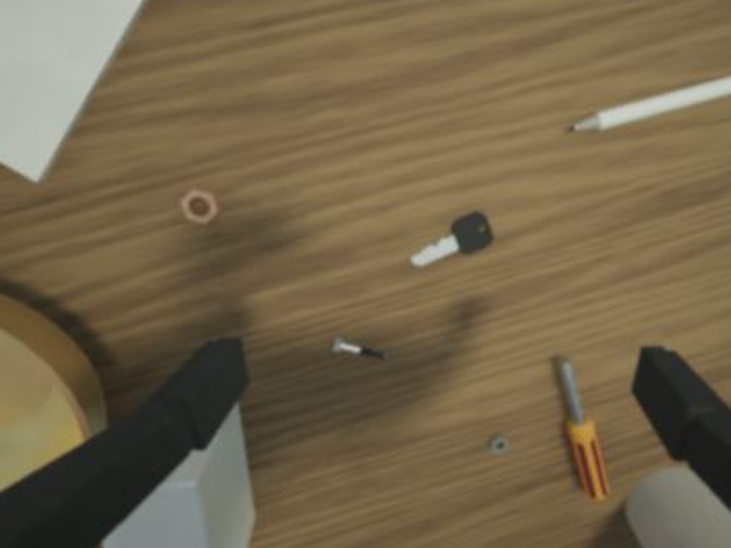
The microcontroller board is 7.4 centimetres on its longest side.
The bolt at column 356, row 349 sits 22.1 centimetres from the camera.
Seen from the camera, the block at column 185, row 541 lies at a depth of 19.1 centimetres.
